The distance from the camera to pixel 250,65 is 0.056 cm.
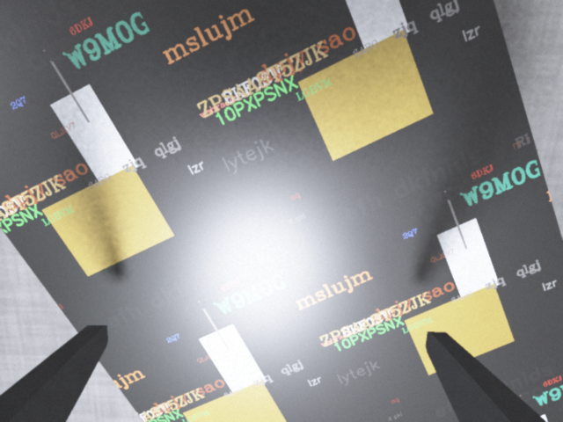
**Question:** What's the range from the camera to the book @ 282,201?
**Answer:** 12.7 cm

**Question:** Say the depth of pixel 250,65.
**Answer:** 0.056 cm can't be right. It looks like about 11.5 cm.

